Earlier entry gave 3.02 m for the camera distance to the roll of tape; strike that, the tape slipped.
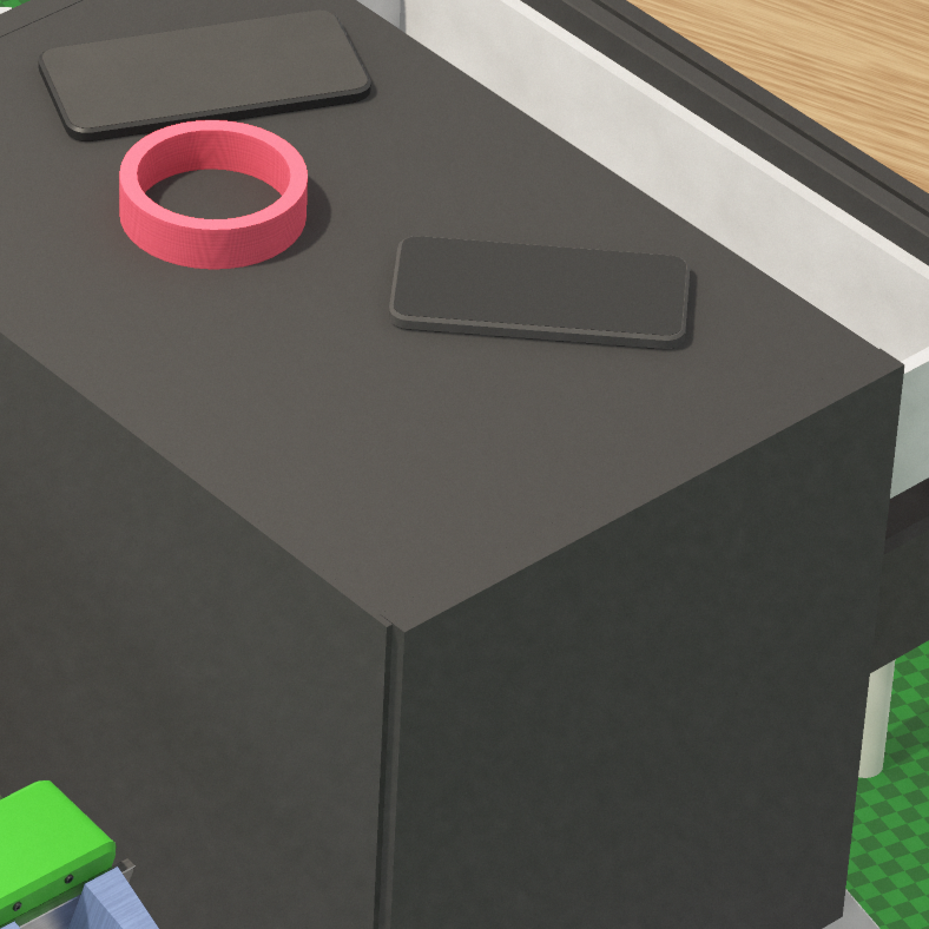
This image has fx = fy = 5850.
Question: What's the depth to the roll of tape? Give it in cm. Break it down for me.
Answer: Real size: about 9.2 cm
Endpoints: (119, 194), (307, 194)
Size in the image = 307 - 119 = 188 px
Depth = focal length * real size / size in the image = 5850 * 9.2 / 188 = 286.3 cm
